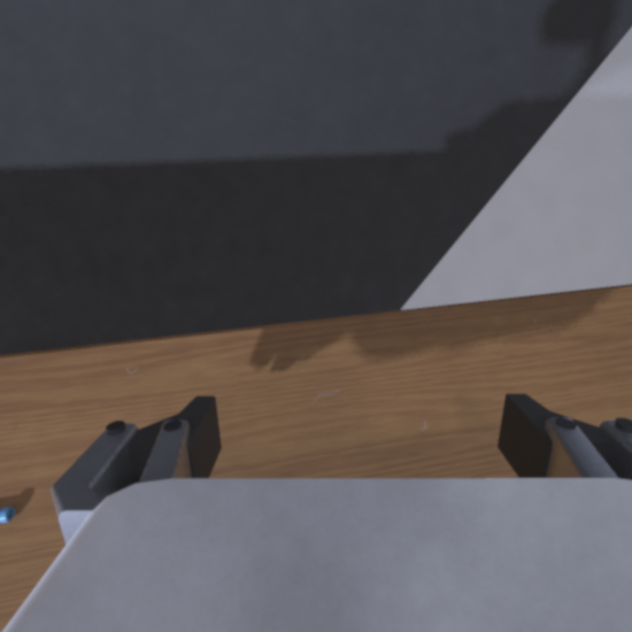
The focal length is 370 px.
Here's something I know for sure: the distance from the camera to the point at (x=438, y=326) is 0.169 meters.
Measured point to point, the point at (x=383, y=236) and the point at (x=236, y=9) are 0.434 meters apart.
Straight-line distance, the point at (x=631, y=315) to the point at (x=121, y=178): 0.515 meters.
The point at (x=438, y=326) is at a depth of 0.169 meters.
